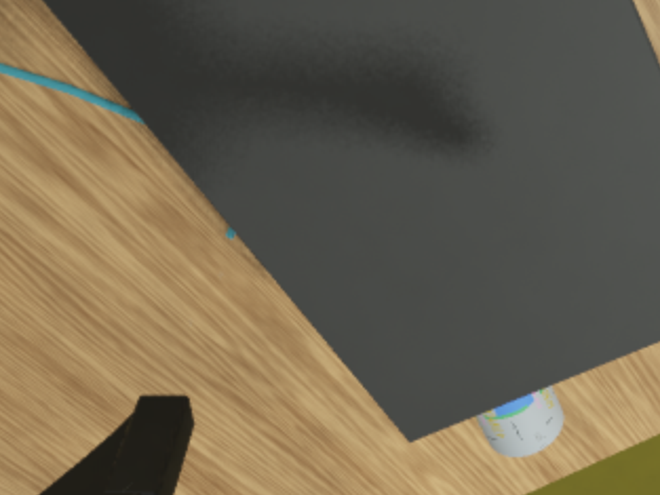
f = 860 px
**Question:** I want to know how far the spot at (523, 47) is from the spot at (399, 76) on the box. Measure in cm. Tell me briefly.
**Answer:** Close to 2.9 centimeters.

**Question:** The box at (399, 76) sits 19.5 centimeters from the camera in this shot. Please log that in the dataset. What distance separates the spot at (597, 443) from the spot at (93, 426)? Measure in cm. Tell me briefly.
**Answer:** Straight line: 22 centimeters.

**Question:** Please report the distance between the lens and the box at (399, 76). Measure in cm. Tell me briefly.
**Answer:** I'll go with the given 19.5 centimeters.

